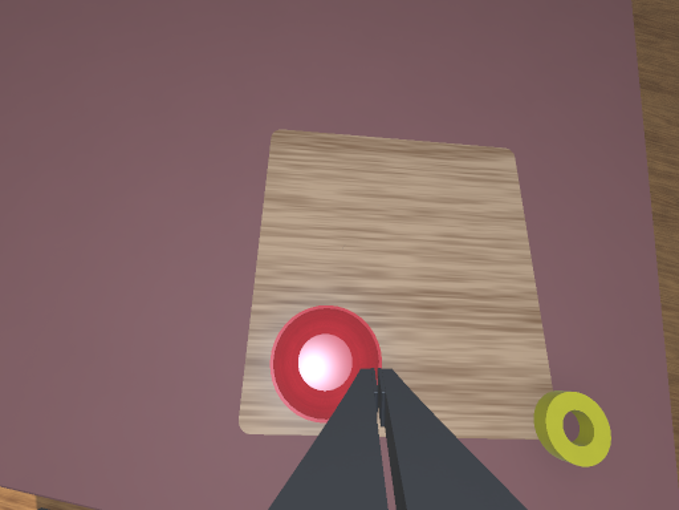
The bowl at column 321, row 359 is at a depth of 34.3 cm.
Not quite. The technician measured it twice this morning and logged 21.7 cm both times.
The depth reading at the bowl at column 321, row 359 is 21.7 cm.
